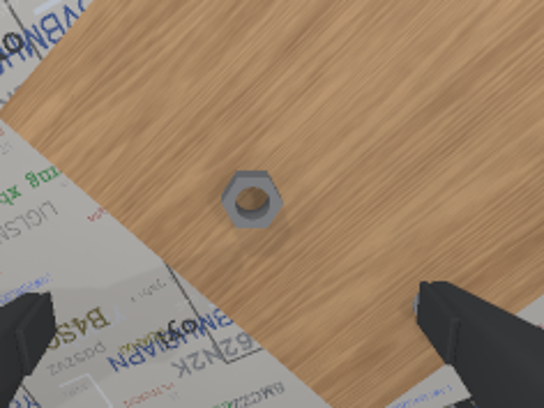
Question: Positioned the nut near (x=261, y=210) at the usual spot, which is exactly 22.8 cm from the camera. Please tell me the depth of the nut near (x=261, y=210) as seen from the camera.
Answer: 22.8 cm

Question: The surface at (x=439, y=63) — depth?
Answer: about 21.9 cm

